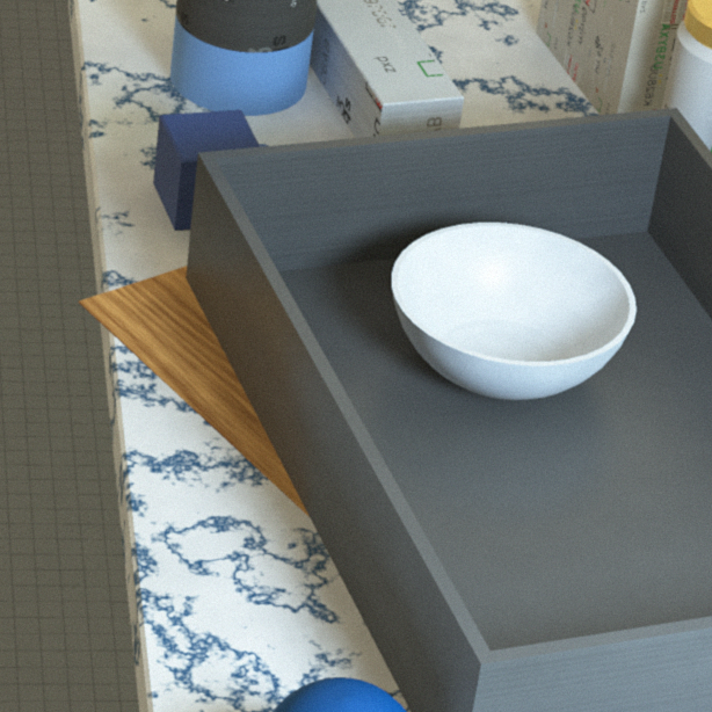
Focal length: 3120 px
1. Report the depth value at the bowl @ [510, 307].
5.1 feet
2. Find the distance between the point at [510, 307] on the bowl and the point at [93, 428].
3.7 feet
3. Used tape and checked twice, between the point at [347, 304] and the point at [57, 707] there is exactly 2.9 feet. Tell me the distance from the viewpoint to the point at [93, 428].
8.7 feet
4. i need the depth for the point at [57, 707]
7.8 feet
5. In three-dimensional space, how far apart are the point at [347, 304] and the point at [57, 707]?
2.9 feet
